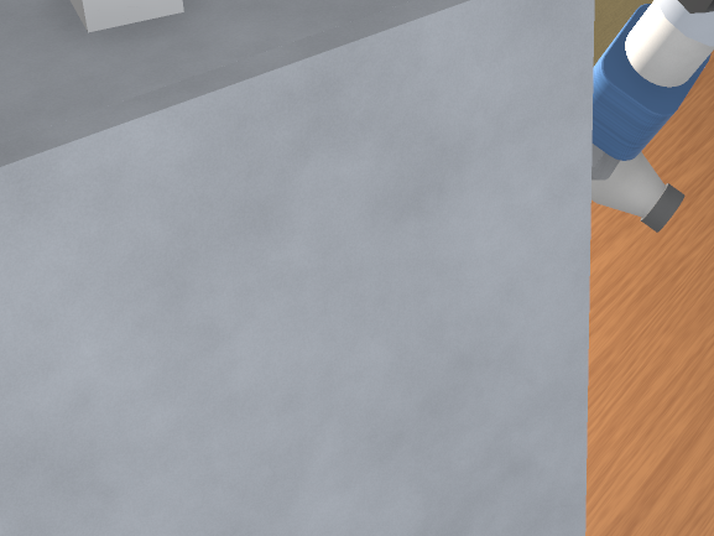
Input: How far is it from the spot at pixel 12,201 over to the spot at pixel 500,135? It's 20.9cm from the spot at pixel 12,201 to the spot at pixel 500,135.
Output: 20.9cm
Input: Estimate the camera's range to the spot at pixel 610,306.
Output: about 165.3cm
